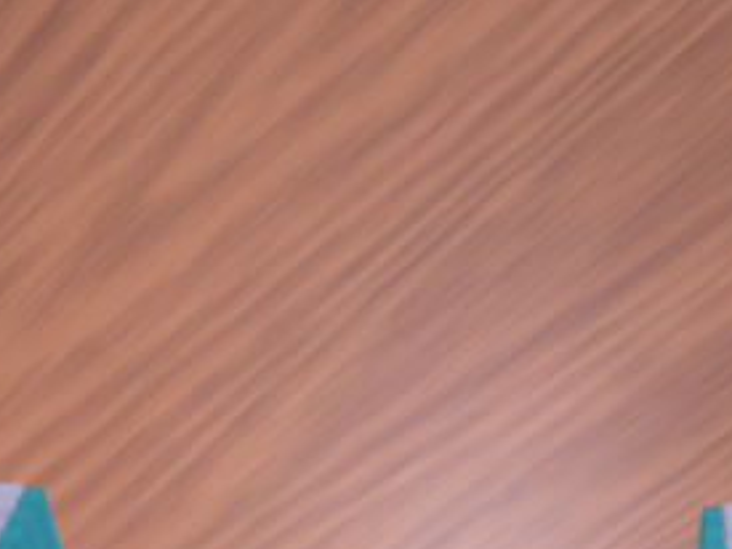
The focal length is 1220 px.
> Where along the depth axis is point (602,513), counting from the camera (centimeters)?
52.8
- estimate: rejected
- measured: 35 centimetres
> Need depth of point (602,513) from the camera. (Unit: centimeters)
35
